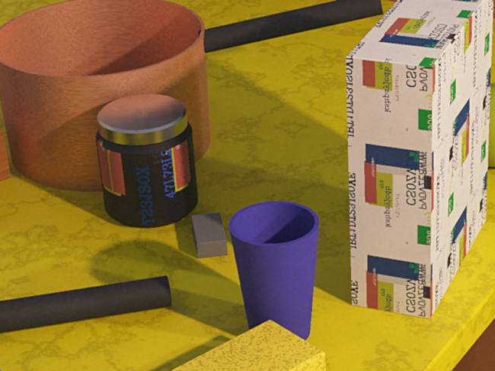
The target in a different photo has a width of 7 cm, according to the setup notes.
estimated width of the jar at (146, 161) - 8 cm
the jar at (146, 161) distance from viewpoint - 118 cm
